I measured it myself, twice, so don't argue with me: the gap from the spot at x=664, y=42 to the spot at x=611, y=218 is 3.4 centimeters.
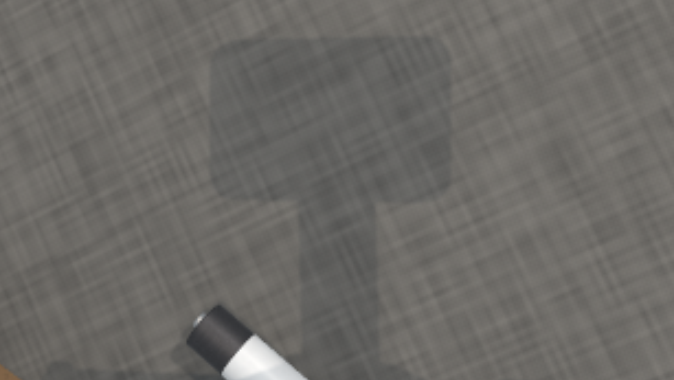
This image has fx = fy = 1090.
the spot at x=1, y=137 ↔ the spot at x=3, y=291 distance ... 3.3 centimeters
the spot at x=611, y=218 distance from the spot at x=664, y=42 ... 3.4 centimeters
